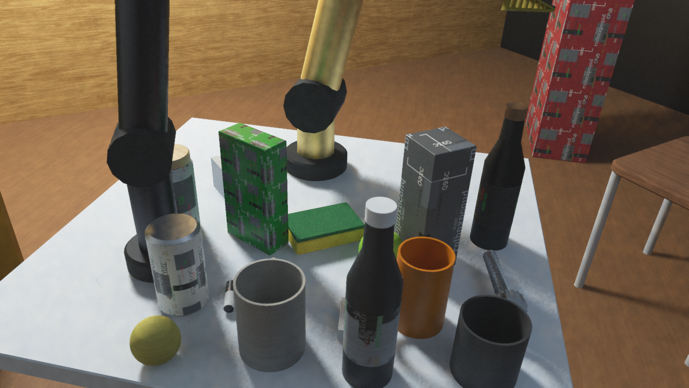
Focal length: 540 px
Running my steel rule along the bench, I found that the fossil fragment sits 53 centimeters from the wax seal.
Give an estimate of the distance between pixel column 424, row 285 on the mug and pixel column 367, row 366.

12 centimeters

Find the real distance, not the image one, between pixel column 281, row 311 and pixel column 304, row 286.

4 centimeters

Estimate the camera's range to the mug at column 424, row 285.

63 centimeters

